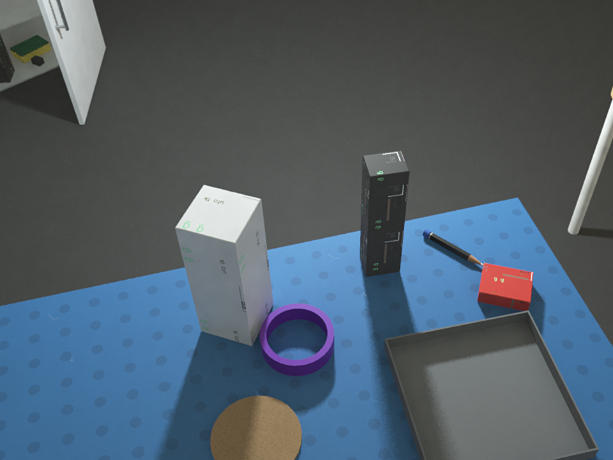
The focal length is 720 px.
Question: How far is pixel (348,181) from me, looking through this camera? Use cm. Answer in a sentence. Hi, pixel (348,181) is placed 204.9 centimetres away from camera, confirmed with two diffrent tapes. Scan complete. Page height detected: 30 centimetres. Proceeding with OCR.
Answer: In camera coordinates, pixel (348,181) has a depth of 204.9 centimetres.

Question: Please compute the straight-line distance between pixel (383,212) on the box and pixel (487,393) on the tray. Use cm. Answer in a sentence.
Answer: Pixel (383,212) on the box and pixel (487,393) on the tray are 25 centimetres apart.

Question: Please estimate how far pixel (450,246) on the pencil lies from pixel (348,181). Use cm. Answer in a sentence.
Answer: In the real scene, pixel (450,246) on the pencil and pixel (348,181) are separated by 107.3 centimetres, point to point.

